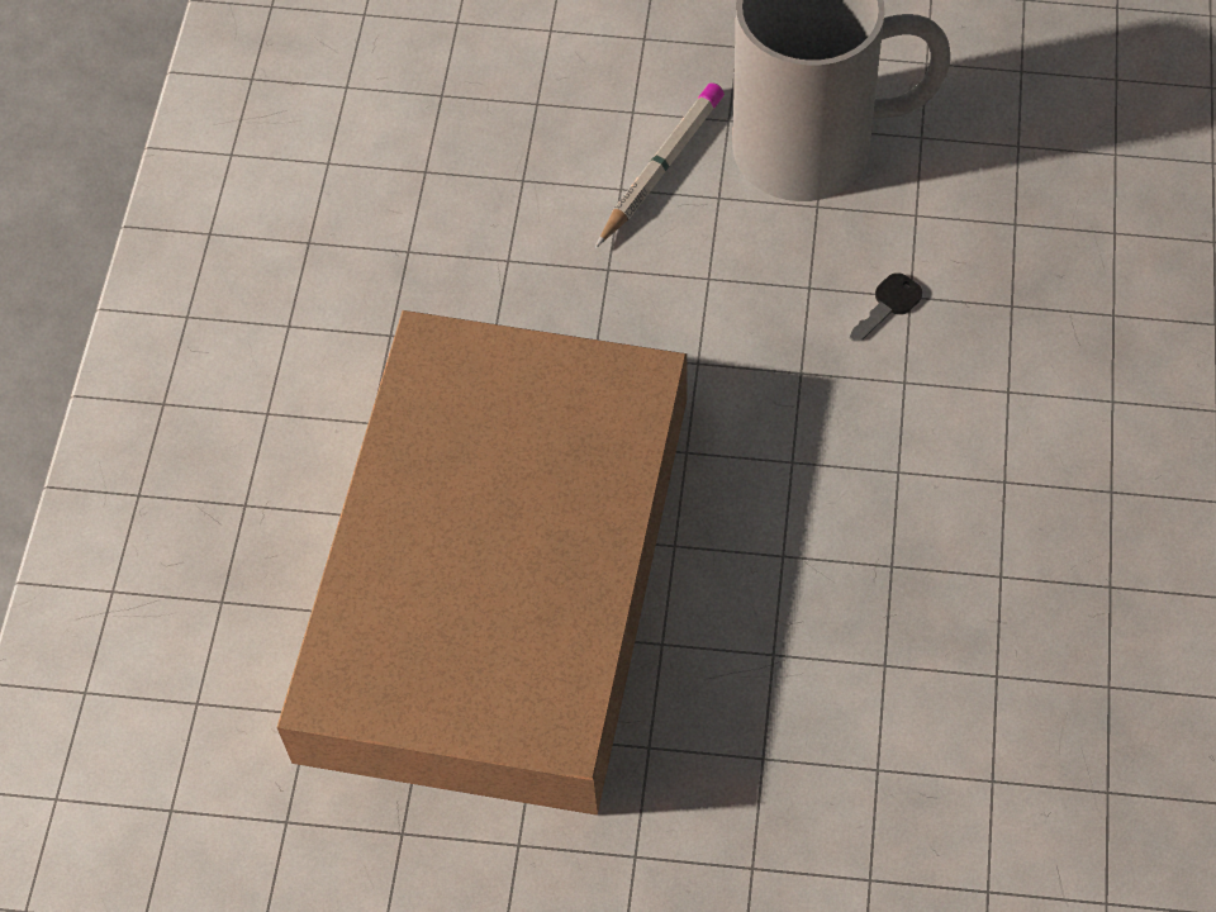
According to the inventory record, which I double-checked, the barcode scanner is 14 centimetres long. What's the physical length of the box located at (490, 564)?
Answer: 21.7 centimetres
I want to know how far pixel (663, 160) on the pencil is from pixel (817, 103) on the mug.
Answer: 10.2 centimetres
